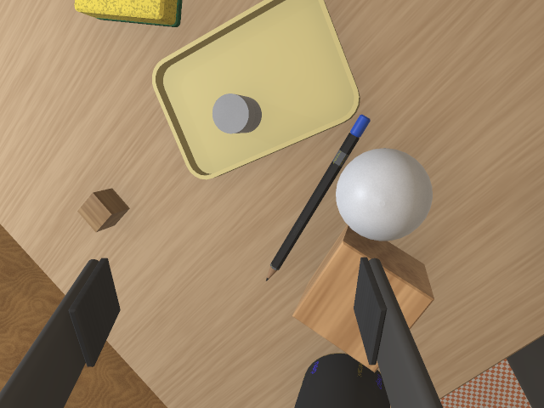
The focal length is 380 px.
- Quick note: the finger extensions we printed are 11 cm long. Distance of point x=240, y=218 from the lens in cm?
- Approx. 29.7 cm.
